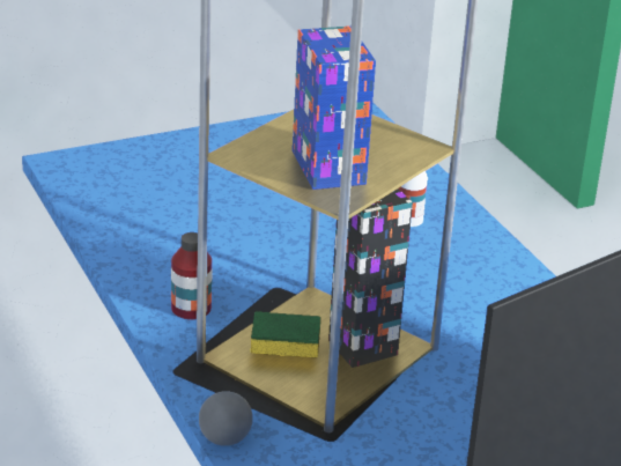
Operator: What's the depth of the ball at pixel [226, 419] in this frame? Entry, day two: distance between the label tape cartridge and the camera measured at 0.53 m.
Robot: 1.87 m
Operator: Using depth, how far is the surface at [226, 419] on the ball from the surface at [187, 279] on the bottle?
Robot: 0.29 m
